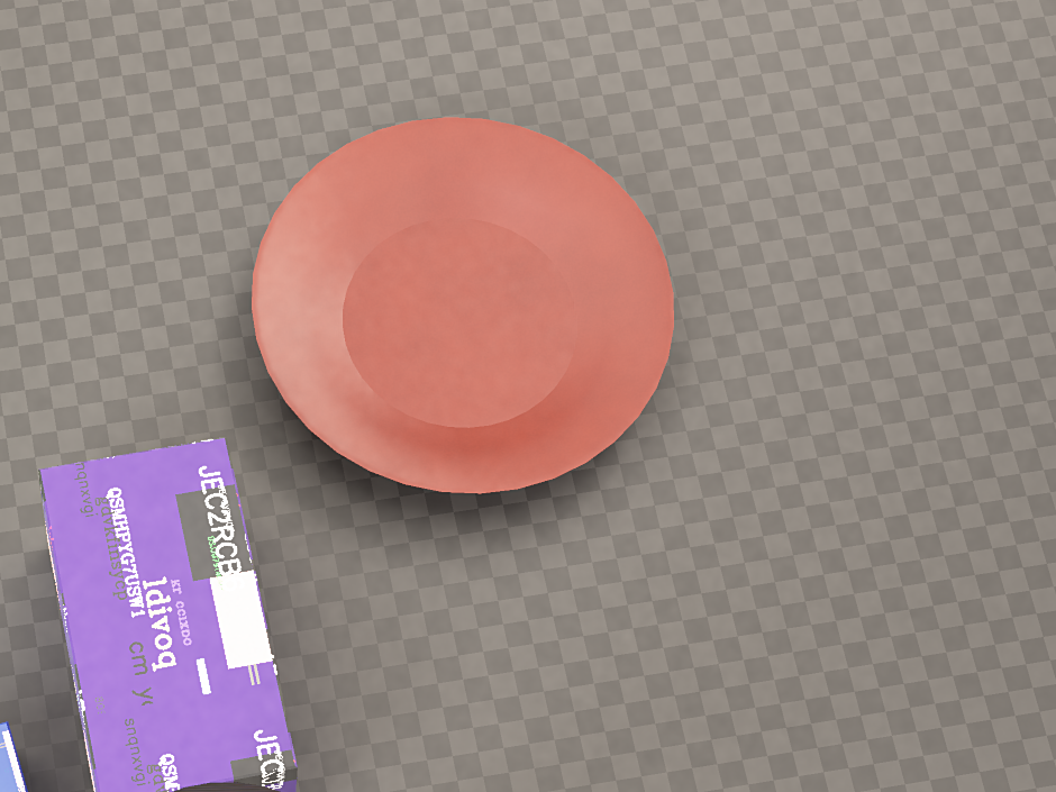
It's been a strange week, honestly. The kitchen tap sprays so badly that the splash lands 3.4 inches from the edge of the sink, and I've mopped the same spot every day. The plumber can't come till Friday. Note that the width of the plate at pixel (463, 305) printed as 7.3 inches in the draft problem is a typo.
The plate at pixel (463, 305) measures 6.5 inches across.
